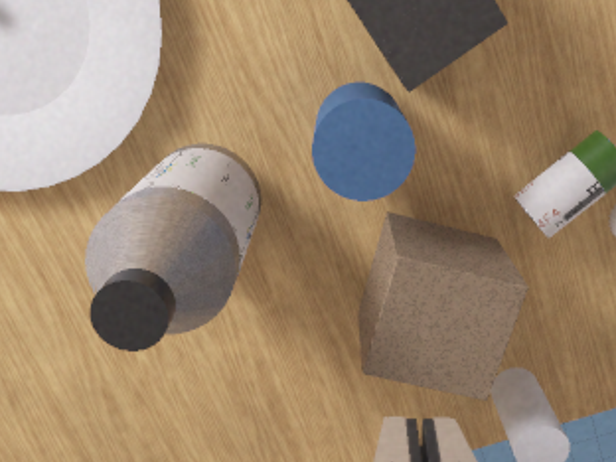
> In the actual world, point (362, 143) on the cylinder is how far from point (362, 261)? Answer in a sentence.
Between point (362, 143) on the cylinder and point (362, 261), the distance is 11.5cm.
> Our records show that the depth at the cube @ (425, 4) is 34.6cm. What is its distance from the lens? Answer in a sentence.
The cube @ (425, 4) sits 34.6cm from the camera.
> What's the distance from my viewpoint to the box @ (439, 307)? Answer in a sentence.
The camera is separated from the box @ (439, 307) by 37cm.
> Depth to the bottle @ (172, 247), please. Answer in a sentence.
The z-distance from the camera to the bottle @ (172, 247) is 30.2cm.
